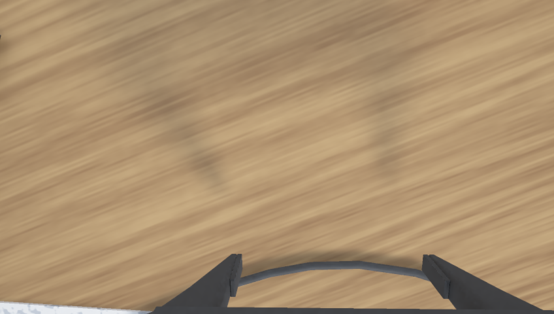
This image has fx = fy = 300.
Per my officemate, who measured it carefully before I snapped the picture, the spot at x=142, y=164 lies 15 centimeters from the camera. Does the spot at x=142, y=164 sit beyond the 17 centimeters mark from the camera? No.
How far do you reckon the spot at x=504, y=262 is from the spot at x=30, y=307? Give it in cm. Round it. 26 centimeters.
